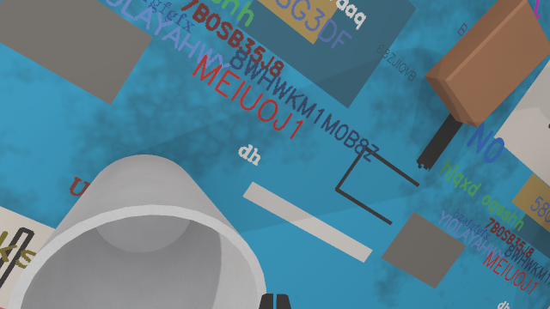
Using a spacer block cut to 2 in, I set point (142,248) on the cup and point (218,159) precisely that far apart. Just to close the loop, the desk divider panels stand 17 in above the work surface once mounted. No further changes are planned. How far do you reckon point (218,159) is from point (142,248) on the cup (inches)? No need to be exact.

Straight line: 2 in.

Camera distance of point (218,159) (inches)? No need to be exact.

The depth is 7 in.

